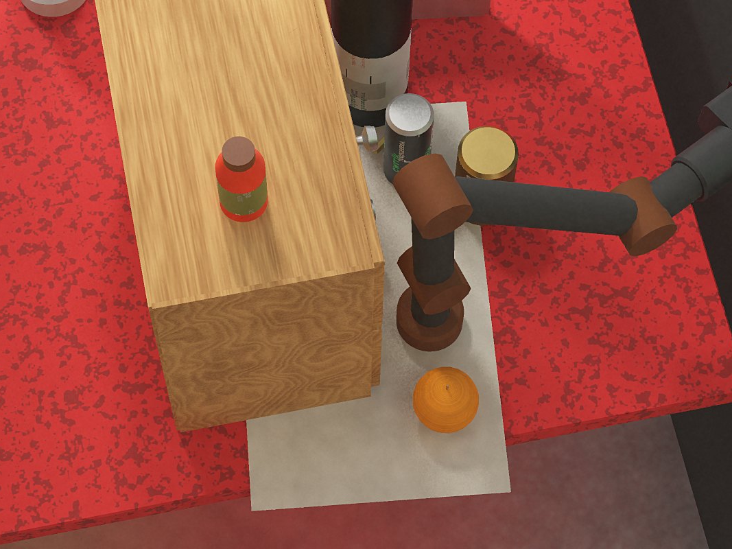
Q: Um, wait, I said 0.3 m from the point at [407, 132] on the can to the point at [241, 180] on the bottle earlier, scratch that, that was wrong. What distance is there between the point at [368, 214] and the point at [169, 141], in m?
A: About 0.2 m, straight-line.
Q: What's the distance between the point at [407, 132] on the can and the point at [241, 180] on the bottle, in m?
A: Approximately 0.38 m.
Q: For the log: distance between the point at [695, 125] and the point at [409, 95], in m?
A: The distance is about 0.57 m.
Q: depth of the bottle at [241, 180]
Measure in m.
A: Roughly 1.78 m.
